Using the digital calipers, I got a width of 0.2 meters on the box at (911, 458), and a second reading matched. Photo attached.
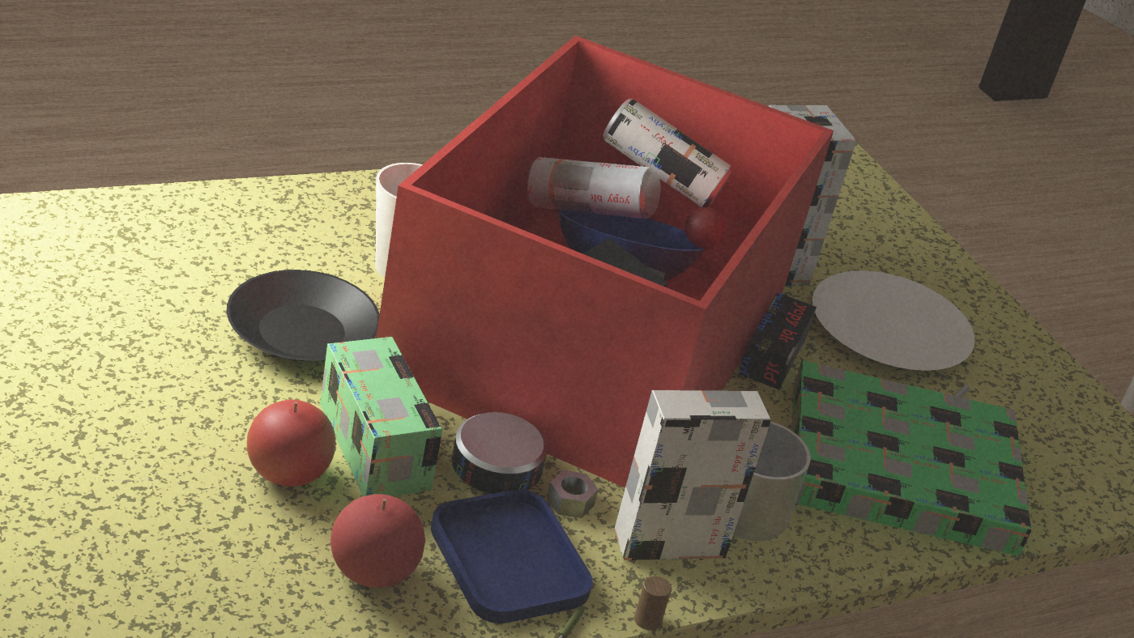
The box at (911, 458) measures 0.2 meters across.
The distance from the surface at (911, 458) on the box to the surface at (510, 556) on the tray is 0.37 meters.
